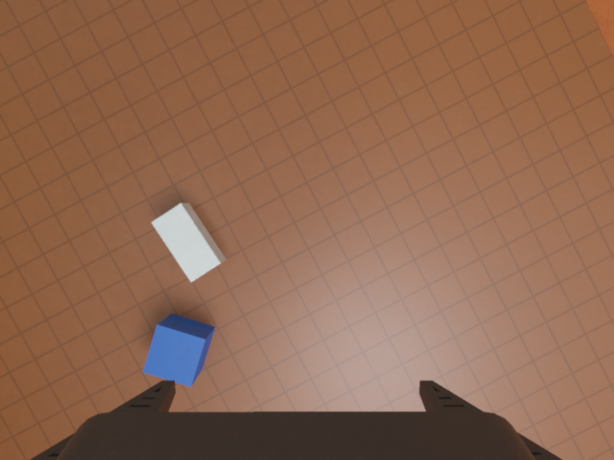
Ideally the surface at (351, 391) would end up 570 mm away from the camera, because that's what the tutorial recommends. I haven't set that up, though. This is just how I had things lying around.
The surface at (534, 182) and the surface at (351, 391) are 283 mm apart.
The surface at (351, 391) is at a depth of 479 mm.
